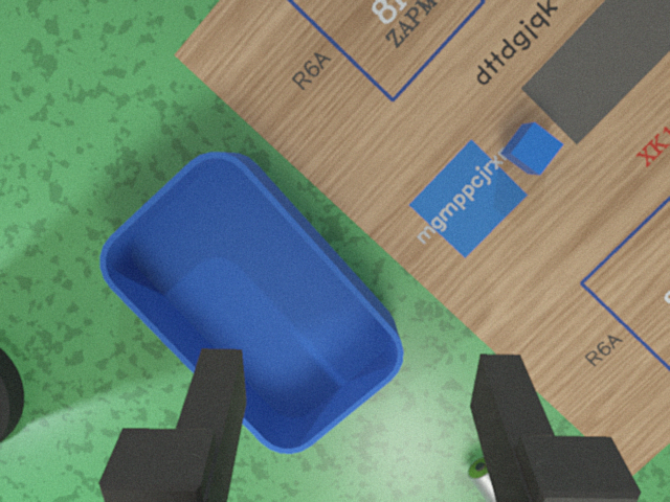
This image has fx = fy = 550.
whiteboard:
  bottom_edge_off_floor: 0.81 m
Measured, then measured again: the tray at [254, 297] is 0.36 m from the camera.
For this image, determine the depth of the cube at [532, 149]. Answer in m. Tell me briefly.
0.32 m.
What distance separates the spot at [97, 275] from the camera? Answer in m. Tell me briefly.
0.36 m.
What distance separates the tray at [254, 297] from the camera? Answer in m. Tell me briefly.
0.36 m, going by the figure you gave.
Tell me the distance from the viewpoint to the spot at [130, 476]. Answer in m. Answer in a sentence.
The camera is 0.12 m from the spot at [130, 476].
